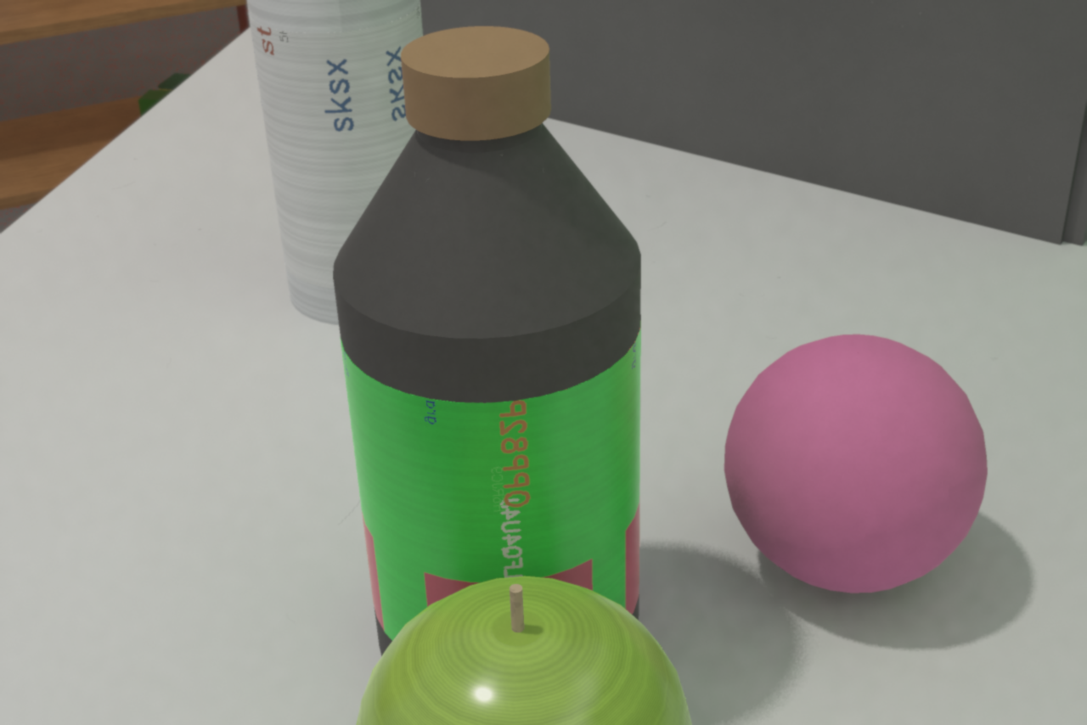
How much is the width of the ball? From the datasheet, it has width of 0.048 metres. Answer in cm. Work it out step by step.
Real size ≈ 4.8 cm (given)
So the width is 4.8 cm.
